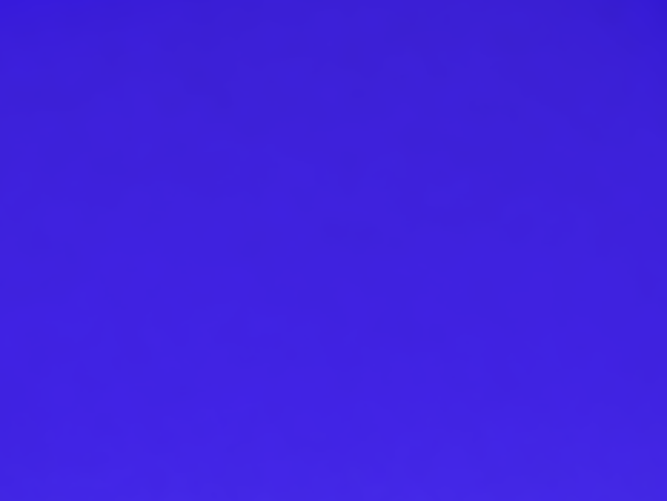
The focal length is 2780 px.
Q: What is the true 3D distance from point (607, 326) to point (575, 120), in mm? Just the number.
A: 41
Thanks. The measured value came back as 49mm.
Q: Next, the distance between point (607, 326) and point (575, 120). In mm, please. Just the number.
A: 49
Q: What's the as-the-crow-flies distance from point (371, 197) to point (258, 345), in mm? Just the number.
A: 37
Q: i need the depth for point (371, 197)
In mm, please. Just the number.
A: 401
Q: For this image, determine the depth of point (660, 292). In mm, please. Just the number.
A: 383
